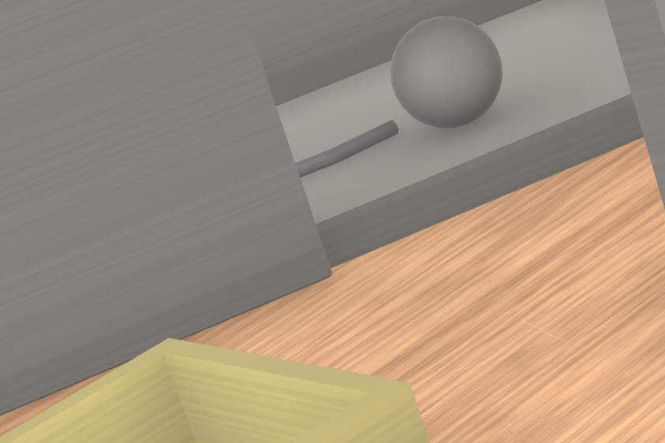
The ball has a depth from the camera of 0.724 metres.
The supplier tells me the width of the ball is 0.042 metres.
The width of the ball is 0.042 metres.
